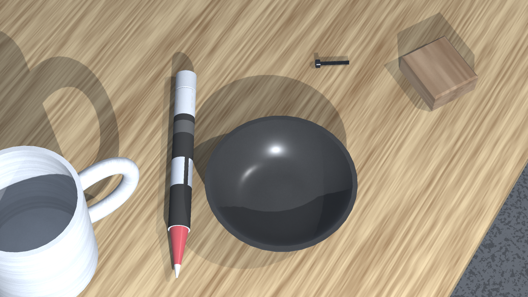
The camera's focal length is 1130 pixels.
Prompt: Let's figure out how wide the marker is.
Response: 13 mm

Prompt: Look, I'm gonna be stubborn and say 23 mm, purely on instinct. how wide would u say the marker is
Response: 13 mm

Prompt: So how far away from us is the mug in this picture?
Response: 691 mm

